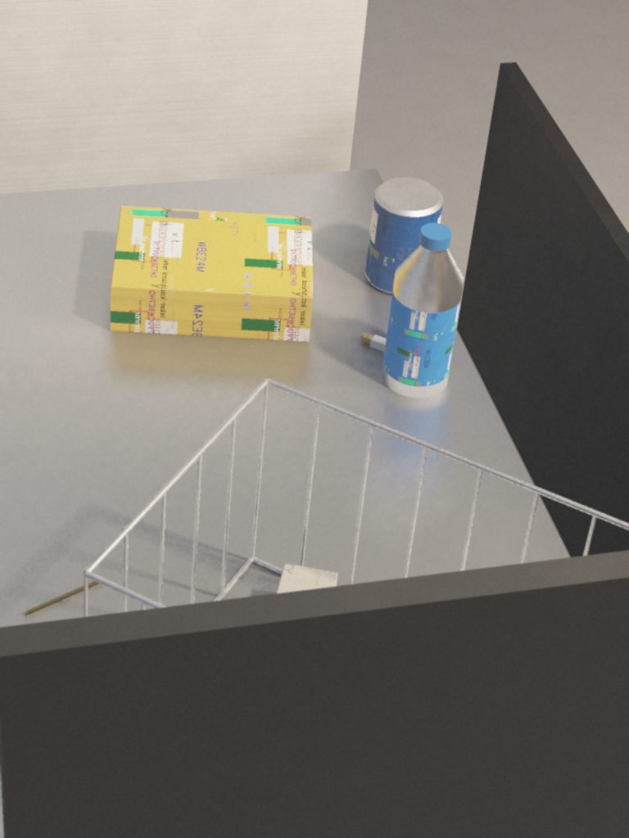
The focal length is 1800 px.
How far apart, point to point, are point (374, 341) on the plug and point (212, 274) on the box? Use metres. 0.18
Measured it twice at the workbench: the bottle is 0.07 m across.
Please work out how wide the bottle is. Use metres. 0.07
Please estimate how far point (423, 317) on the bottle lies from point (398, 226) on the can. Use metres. 0.18
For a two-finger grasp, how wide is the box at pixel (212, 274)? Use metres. 0.22
